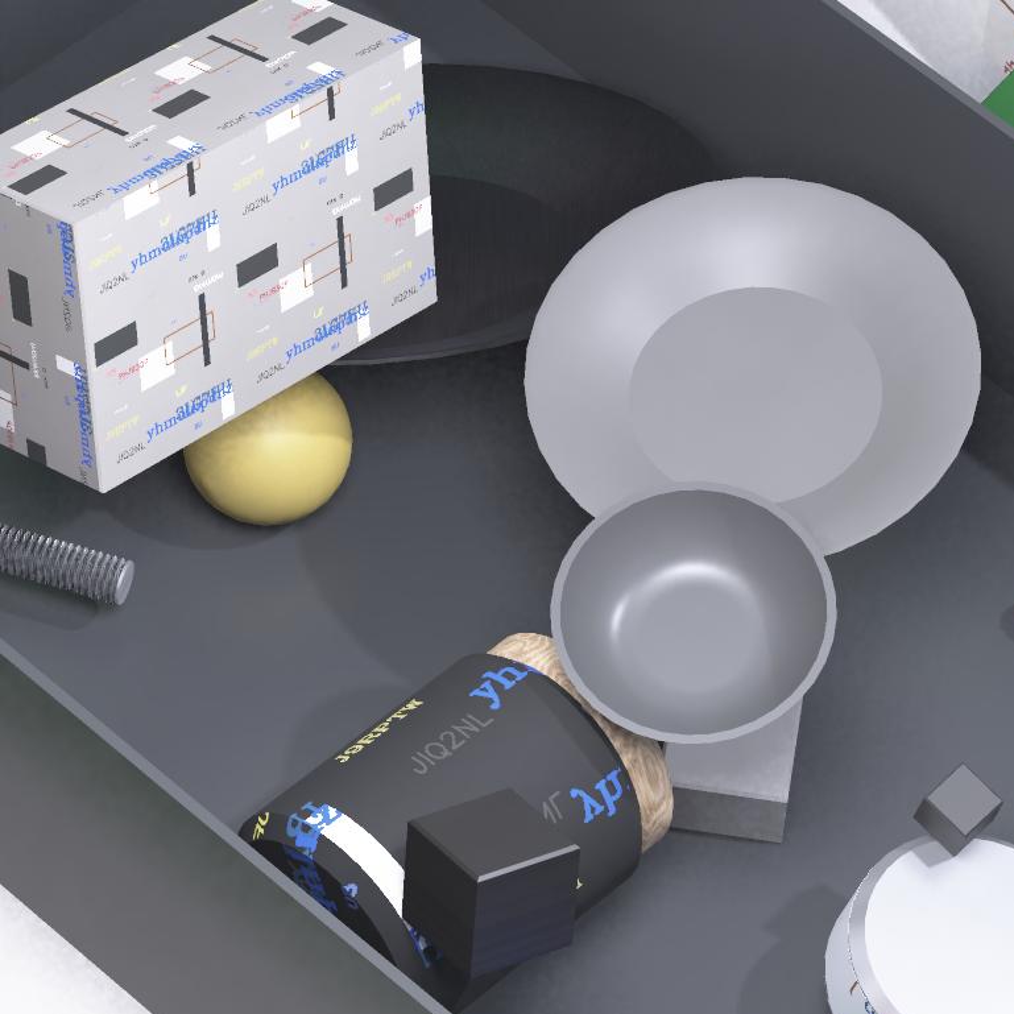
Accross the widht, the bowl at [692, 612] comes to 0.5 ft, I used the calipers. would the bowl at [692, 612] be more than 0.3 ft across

Yes.

